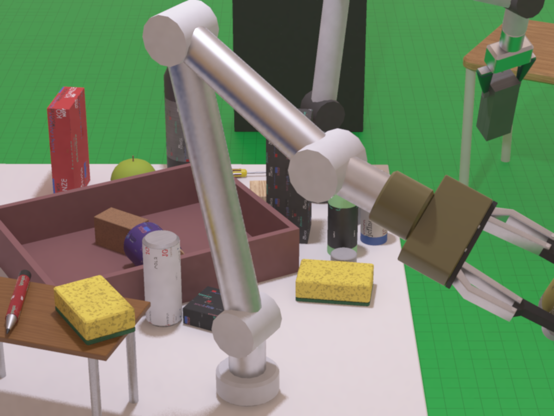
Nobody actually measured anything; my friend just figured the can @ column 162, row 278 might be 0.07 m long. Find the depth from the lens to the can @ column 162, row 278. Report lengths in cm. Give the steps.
Real span ≈ 14.1 cm
Edge pixels: (160, 230), (163, 326)
Span in the image = √((163 - 160)² + (326 - 230)²) = 96 px
Focal length ≈ 1410 px
Depth = focal length · real span / span in the image = 1410 · 14.1 / 96 = 207.1 cm
